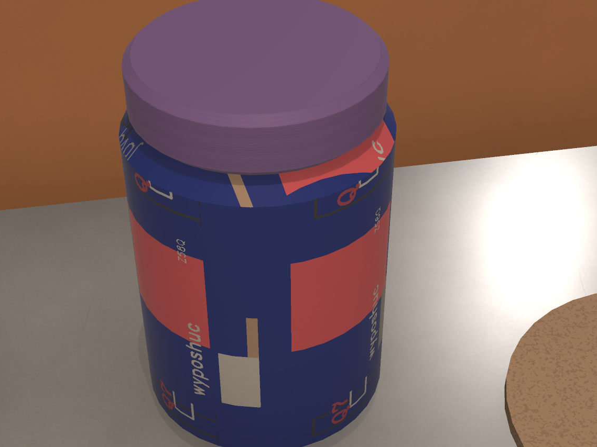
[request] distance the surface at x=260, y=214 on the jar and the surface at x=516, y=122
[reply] 18.1 cm.
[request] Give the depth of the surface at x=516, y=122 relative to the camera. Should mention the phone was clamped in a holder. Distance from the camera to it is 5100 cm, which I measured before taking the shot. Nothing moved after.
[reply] 5100 cm can't be right. It looks like about 37 cm.
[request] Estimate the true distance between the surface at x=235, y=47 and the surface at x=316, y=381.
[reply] 8.4 cm.
